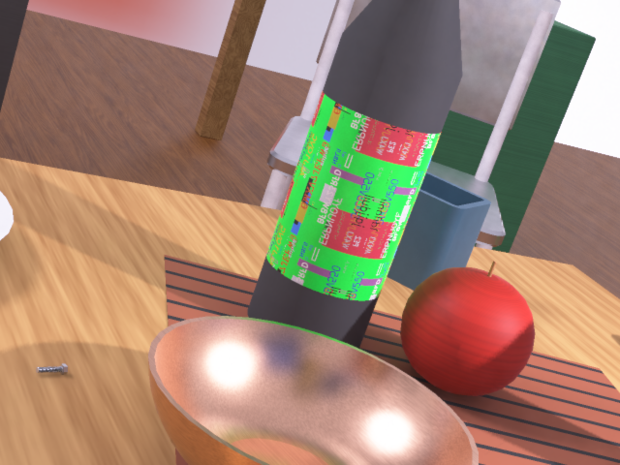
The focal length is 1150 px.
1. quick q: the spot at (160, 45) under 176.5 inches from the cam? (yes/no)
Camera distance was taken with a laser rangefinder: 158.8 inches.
Yes
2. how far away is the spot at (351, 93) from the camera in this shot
20.3 inches
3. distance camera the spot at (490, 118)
71.4 inches
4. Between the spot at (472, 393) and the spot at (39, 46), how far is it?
118.9 inches
